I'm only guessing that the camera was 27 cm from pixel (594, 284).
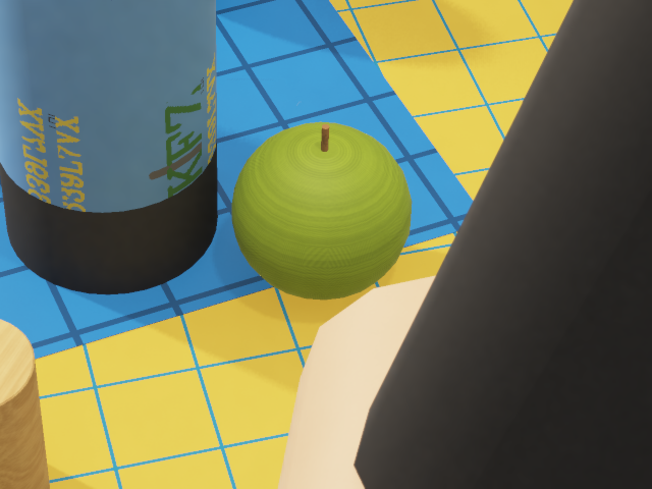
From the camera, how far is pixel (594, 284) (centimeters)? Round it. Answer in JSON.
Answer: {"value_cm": 26}
